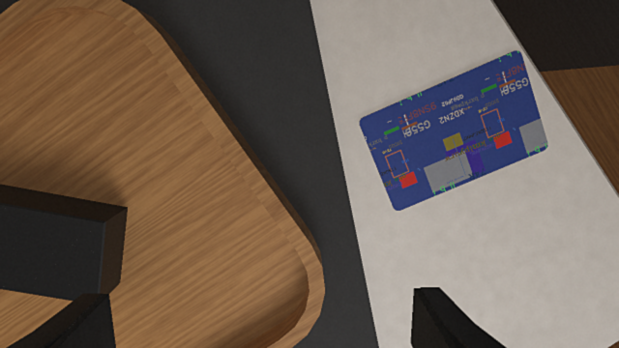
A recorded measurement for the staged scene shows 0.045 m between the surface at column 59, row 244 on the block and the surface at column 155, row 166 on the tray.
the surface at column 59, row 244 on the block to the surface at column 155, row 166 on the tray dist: 0.045 m.
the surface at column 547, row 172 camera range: 0.162 m.
